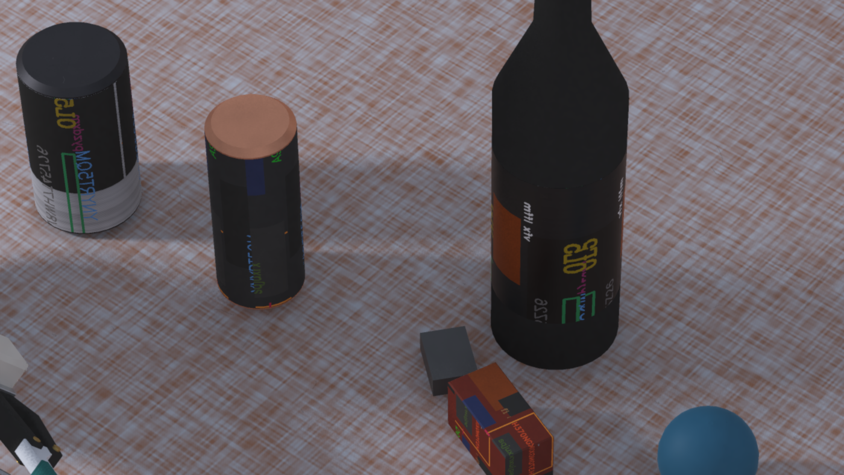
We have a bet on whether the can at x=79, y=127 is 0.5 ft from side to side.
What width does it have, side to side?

The width across the can at x=79, y=127 works out to 0.2 ft.

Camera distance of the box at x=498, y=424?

The depth of the box at x=498, y=424 is 5.9 ft.

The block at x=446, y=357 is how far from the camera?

The camera depth at the block at x=446, y=357 is 6.1 ft.

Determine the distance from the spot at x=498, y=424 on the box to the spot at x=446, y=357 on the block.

In the real scene, the spot at x=498, y=424 on the box and the spot at x=446, y=357 on the block are separated by 0.3 ft, point to point.

